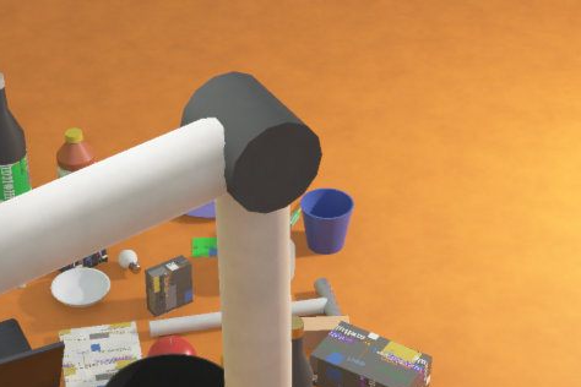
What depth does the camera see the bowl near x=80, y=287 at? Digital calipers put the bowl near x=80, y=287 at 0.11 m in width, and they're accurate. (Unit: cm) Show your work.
True size = 11.0 cm, as given
Edge pixels: (52, 287), (109, 287)
Size in pixels = 109 - 52 = 57 px
Focal length ~ 1390 px
Depth = focal length * true size / size in pixels = 1390 * 11.0 / 57 = 268.2 cm
